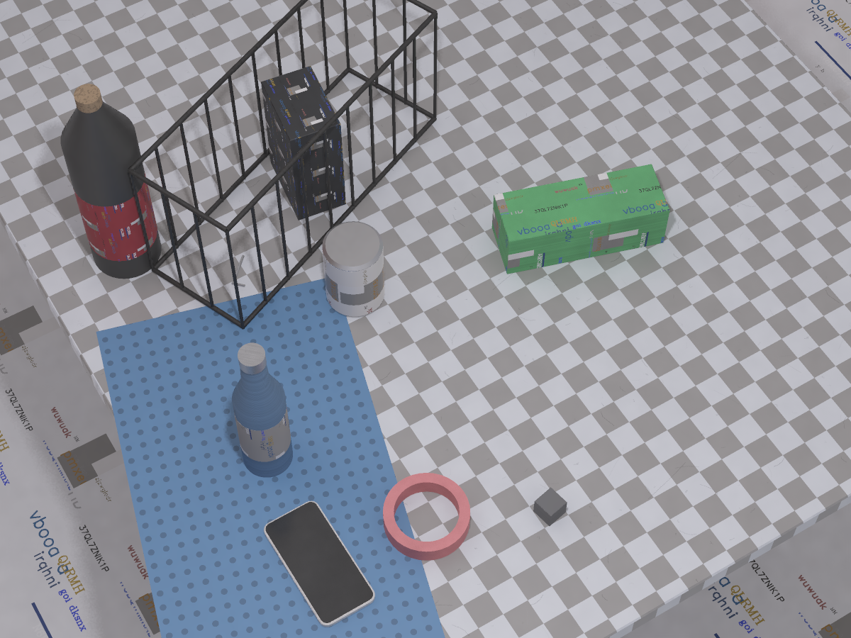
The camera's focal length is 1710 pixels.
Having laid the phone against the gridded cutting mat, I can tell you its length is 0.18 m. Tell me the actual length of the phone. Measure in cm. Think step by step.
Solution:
True size ≈ 18.0 cm (your figure)
So the length is 18.0 cm.
